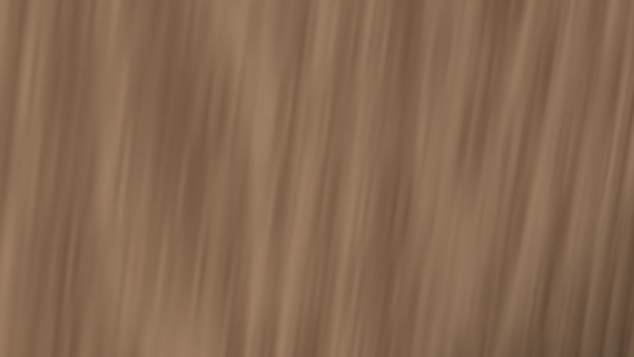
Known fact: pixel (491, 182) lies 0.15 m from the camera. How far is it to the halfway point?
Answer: 0.075 m
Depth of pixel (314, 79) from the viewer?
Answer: 0.138 m
